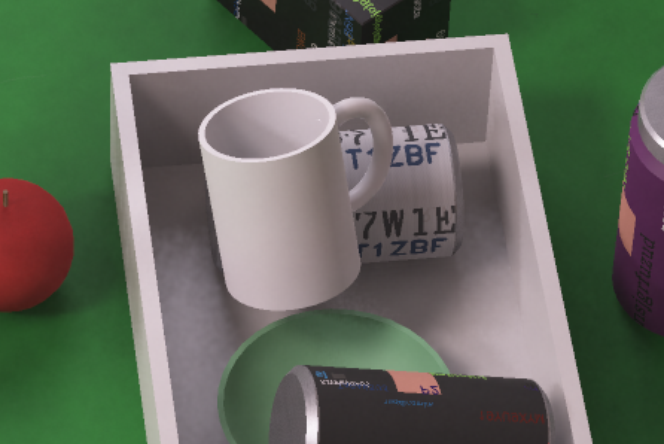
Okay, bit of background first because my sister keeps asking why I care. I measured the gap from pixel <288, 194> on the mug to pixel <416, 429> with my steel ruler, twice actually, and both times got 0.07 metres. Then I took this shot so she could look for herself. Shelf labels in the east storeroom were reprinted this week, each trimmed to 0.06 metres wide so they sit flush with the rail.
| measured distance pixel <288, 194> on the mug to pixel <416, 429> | 0.07 metres |
